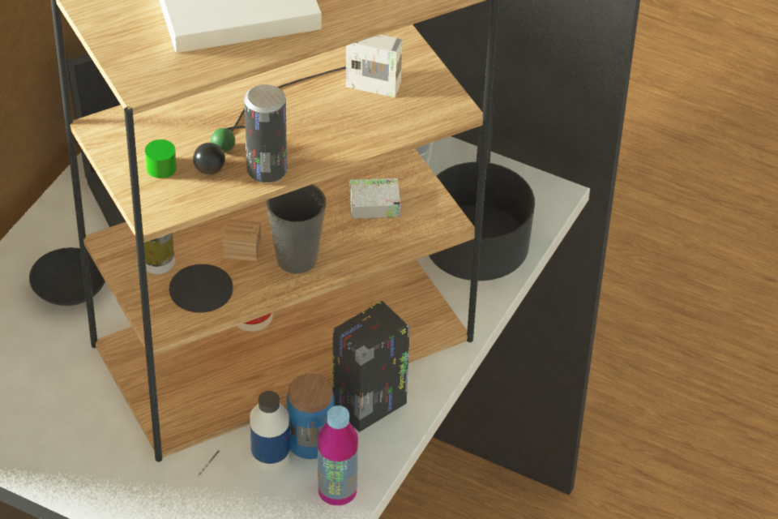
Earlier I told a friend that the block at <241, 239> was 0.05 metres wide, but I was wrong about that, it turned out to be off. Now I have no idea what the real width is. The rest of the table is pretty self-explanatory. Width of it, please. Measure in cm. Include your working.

Depth ≈ 307.7 cm
Edges: (224, 237), (260, 241)
Apparent size = √((260 - 224)² + (241 - 237)²) = 36 px
Focal length ≈ 2200 px
Physical size = depth × apparent size / focal length = 307.7 × 36 / 2200 = 5.0 cm
